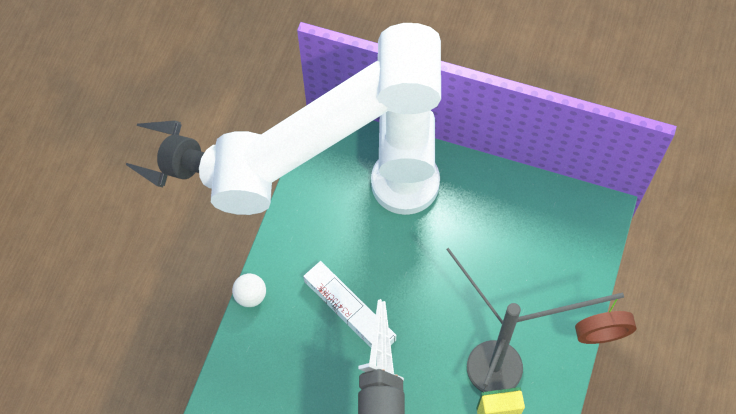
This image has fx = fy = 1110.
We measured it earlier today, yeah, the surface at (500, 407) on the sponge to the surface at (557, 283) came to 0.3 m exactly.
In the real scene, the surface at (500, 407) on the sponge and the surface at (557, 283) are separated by 0.3 m, point to point.
